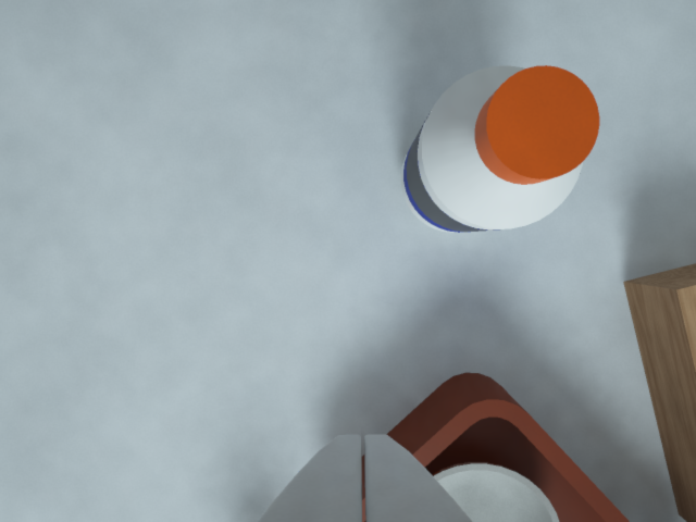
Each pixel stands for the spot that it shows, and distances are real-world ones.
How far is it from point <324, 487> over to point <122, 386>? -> 20.1 centimetres
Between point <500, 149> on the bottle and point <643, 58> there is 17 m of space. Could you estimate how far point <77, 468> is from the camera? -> 25.3 centimetres
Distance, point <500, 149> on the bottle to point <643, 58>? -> 17 m can't be right. It looks like about 16.8 centimetres.
